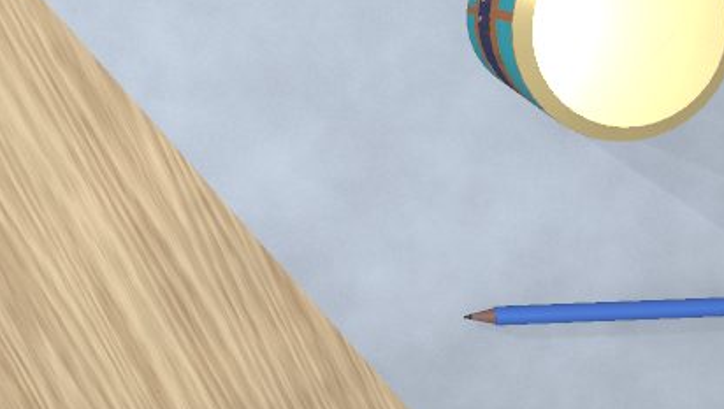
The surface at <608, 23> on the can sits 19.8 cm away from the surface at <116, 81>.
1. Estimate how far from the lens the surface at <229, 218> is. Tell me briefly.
Depth: 37.8 cm.
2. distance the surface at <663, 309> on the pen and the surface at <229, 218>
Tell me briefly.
16.4 cm
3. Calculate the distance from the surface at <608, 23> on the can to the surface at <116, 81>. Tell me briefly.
It comes to 19.8 cm.
